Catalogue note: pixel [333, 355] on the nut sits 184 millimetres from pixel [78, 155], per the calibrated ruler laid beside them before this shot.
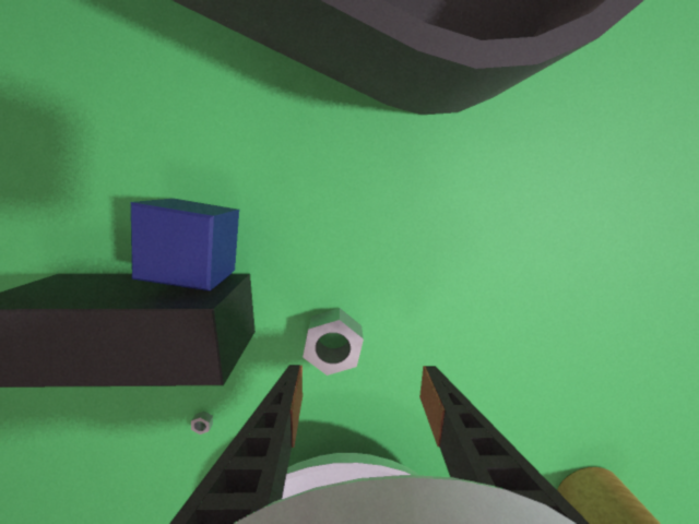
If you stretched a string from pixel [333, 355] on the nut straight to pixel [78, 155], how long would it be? 184 millimetres.
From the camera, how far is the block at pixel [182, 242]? 135 millimetres.
